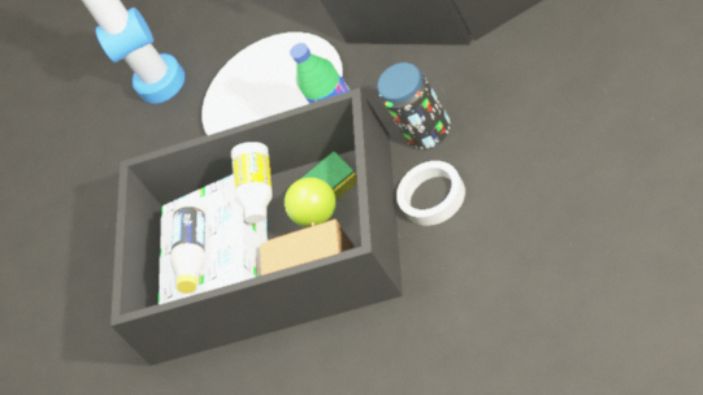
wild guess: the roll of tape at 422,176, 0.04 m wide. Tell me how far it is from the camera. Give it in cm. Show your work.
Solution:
Actual size ~ 9.3 cm
Edge pixels: (404, 211), (457, 175)
Size in pixels = sqrt((457 - 404)**2 + (211 - 175)**2) = 64 px
Focal length ~ 1620 px
Distance = focal length * actual size / size in pixels = 1620 * 9.3 / 64 = 235.4 cm
